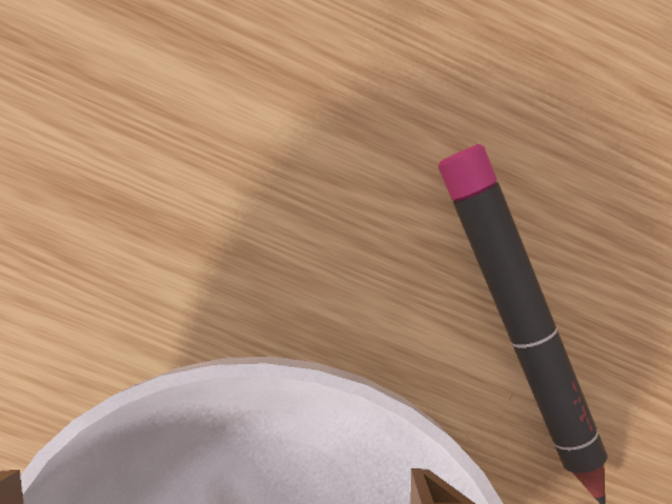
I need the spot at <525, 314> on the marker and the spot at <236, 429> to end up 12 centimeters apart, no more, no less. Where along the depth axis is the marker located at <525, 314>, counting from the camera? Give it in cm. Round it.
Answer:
16 centimeters.
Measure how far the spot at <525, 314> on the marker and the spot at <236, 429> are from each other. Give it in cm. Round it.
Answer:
9 centimeters.
